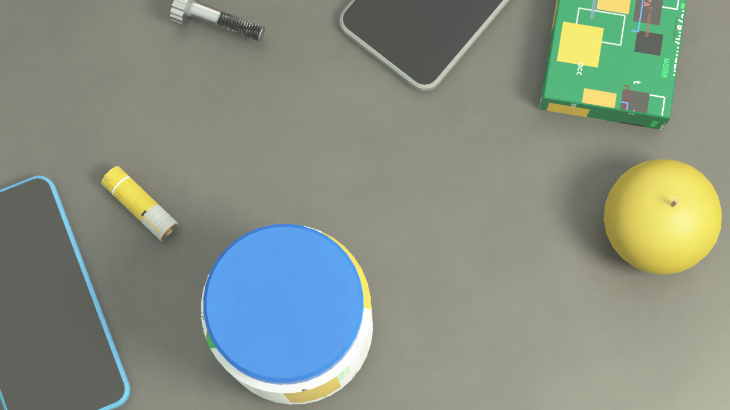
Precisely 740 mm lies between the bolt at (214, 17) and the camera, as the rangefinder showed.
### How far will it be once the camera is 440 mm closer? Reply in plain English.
It works out to 300 mm.

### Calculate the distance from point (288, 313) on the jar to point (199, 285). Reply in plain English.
Point (288, 313) on the jar and point (199, 285) are 105 mm apart.

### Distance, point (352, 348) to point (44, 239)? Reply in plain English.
The segment joining point (352, 348) and point (44, 239) has a length of 185 mm.

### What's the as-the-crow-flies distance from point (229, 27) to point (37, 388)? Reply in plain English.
The distance from point (229, 27) to point (37, 388) is 213 mm.

